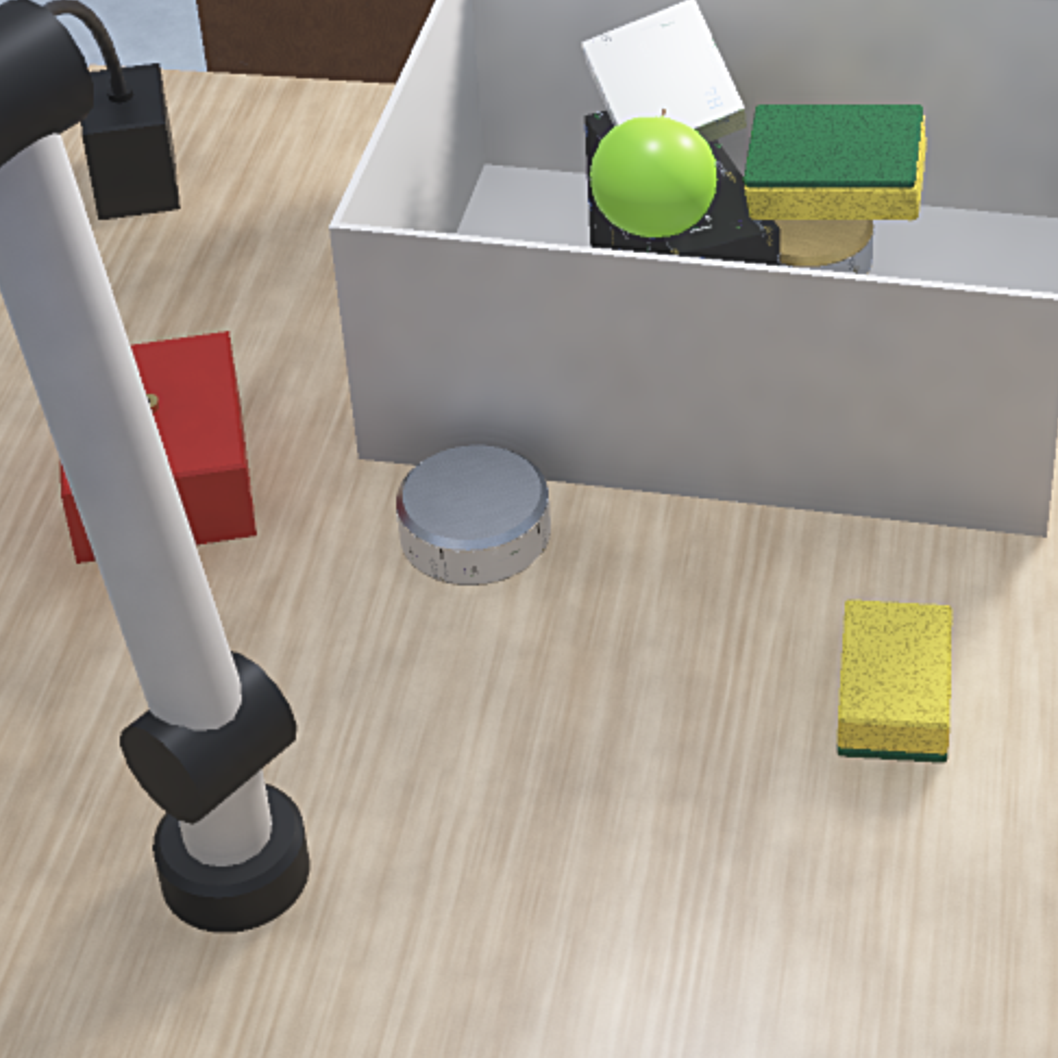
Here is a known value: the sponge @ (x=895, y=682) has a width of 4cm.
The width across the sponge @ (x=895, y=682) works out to 4cm.
